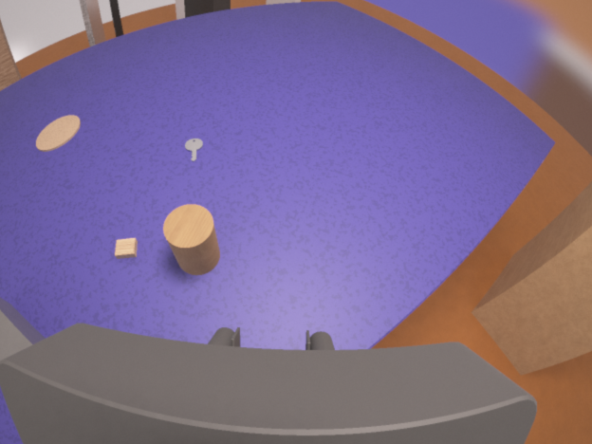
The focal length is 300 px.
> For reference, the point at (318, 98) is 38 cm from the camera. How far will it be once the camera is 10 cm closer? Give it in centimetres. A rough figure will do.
28
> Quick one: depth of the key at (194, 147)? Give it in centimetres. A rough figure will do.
30
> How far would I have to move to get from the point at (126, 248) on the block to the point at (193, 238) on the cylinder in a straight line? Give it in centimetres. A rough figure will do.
8
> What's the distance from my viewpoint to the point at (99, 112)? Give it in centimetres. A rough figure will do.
33
